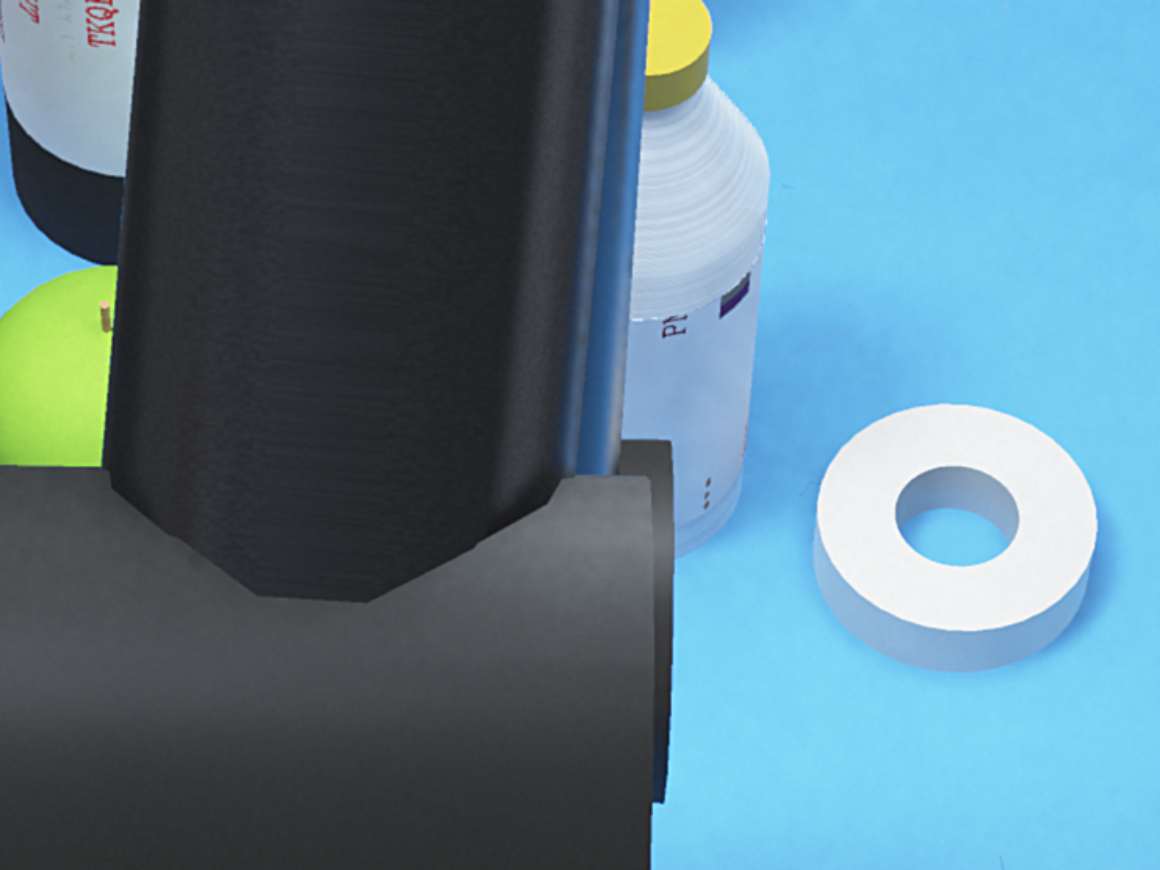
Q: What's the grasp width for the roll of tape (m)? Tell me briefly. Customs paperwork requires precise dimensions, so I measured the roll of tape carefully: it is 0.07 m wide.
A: For the roll of tape, the width is 0.07 metres.
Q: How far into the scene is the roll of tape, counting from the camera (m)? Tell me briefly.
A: The camera is separated from the roll of tape by 1.29 metres.
